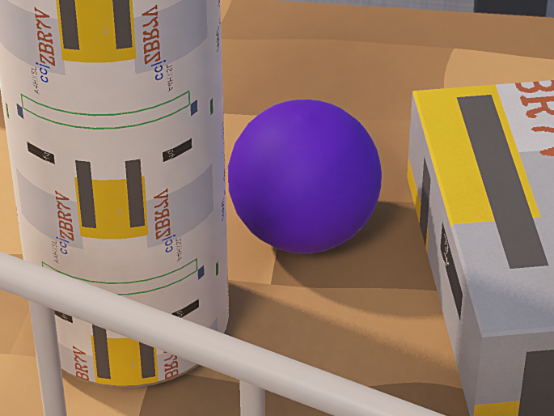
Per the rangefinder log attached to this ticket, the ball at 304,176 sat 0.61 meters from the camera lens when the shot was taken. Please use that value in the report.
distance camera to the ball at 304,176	0.61 meters
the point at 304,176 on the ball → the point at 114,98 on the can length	0.117 meters
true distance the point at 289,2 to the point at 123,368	0.235 meters
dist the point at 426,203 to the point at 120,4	0.188 meters
